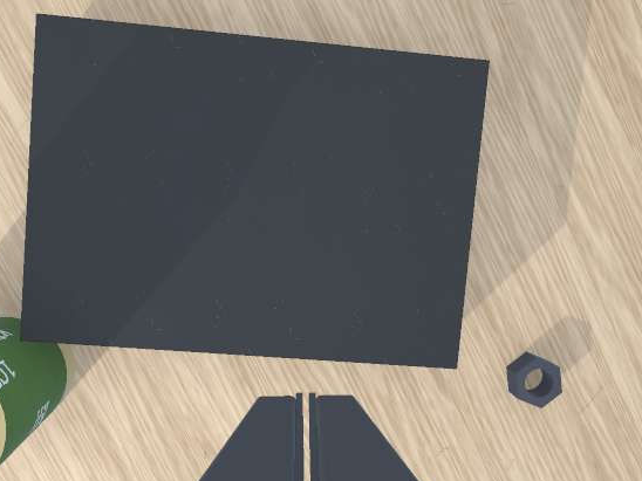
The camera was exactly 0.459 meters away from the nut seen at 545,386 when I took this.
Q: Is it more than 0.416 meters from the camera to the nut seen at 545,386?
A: yes
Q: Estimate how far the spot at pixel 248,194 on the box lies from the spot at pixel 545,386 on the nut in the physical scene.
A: 0.271 meters
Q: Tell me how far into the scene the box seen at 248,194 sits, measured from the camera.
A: 0.379 meters
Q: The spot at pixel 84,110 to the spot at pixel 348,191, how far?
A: 0.172 meters
